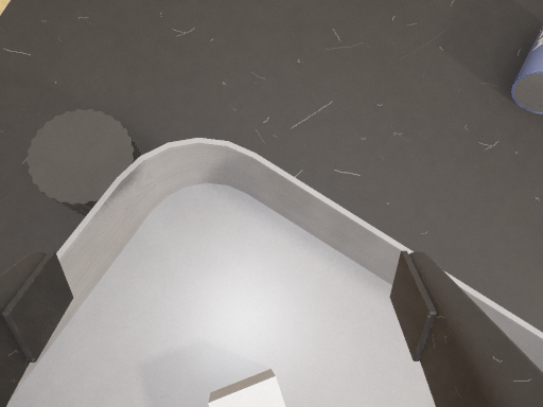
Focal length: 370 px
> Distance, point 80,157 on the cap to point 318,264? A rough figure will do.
It comes to 0.12m.
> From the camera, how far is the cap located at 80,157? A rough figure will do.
About 0.16m from the camera.
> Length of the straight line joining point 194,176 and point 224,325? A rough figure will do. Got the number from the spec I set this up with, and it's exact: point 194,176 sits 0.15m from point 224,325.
I get 0.15m.
